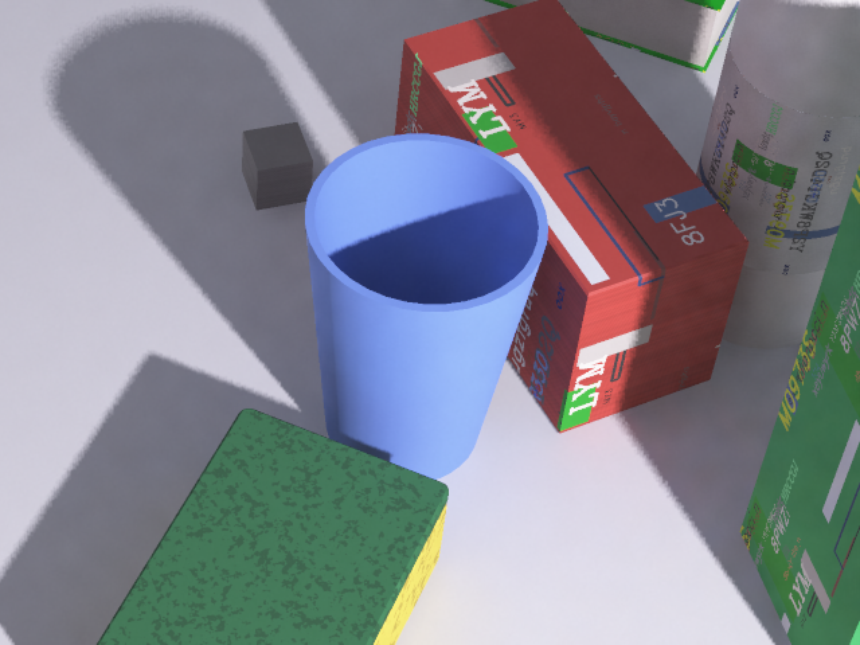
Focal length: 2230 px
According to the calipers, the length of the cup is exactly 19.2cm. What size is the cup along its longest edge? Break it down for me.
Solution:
Real span = 19.2 cm (from the question)
So the length is 19.2 cm.
